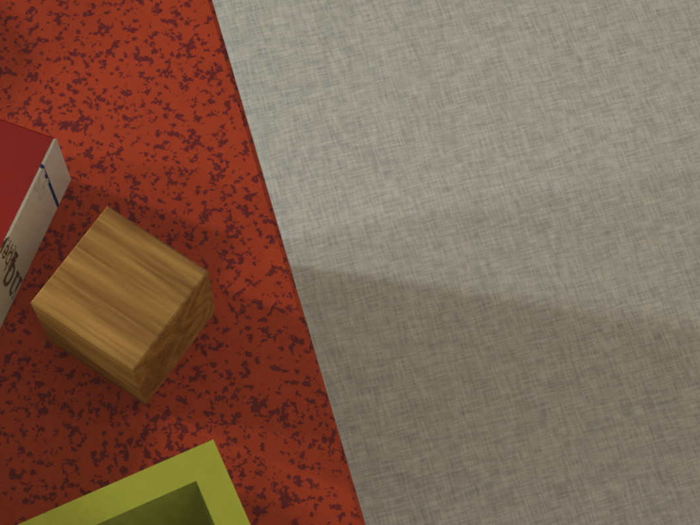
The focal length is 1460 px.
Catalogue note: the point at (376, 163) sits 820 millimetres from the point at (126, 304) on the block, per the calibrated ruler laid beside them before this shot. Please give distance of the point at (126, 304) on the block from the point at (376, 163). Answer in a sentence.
Measured point to point, the point at (126, 304) on the block and the point at (376, 163) are 820 millimetres apart.
